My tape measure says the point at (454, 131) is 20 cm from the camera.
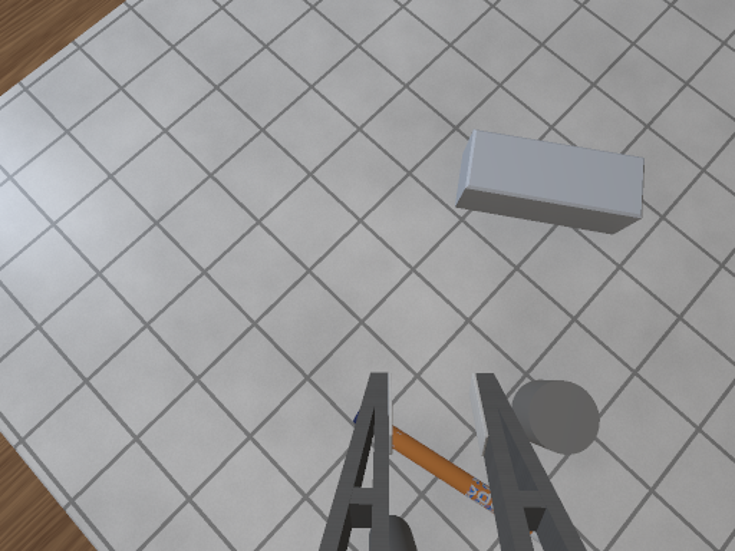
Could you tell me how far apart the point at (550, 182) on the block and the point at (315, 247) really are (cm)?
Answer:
about 9.8 cm
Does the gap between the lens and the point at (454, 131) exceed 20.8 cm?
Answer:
no
